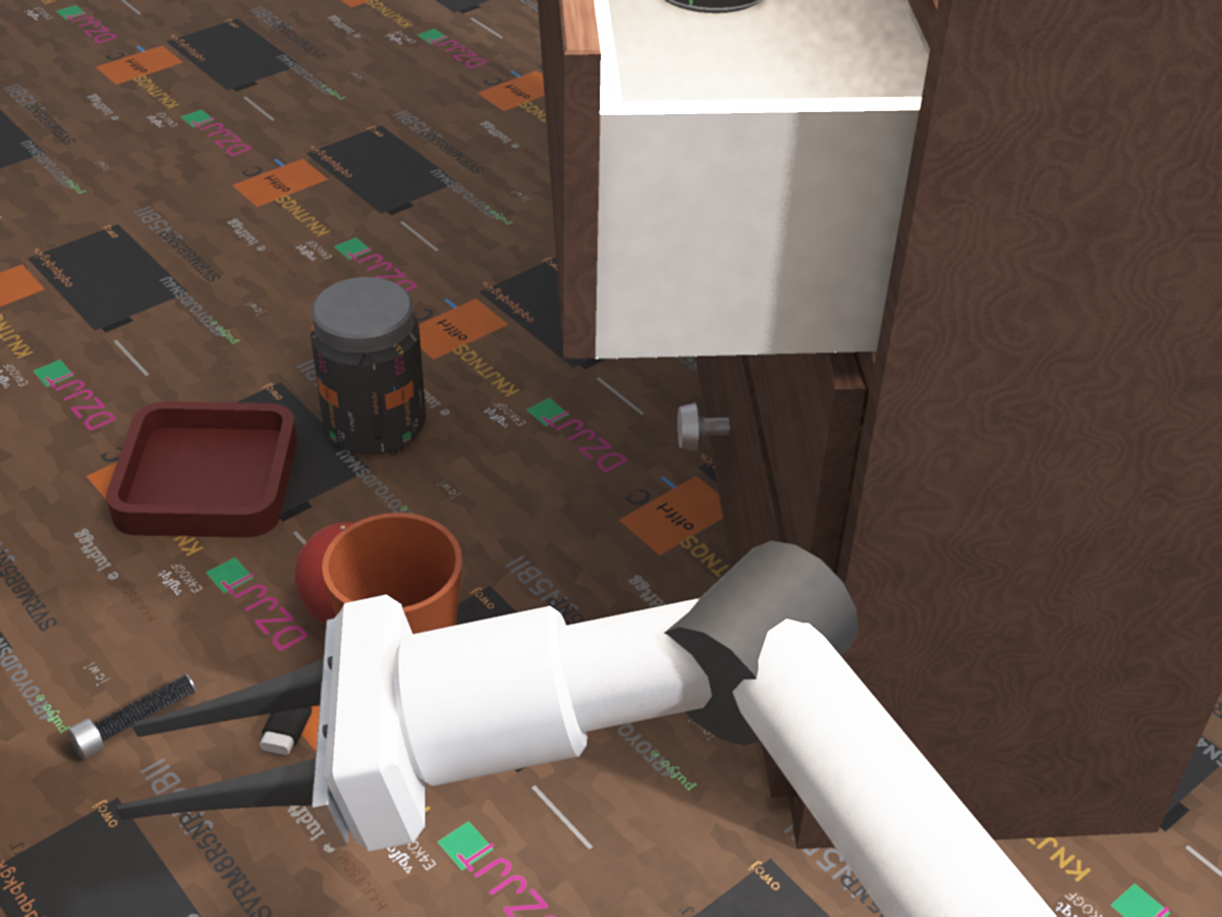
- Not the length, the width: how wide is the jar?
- around 6.4 cm
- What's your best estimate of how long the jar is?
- around 11 cm
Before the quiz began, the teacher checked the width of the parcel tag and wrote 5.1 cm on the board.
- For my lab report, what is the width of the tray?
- around 10.6 cm
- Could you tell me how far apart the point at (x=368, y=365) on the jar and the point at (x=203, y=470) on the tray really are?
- around 13.1 cm
